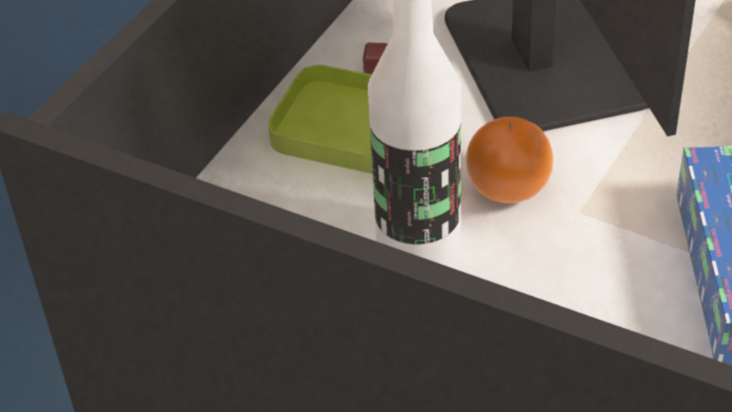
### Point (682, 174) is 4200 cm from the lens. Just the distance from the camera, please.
4200 cm can't be right. It looks like about 127.7 cm.

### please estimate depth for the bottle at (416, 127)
~113 cm.

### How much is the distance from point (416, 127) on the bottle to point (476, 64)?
~33.4 cm.

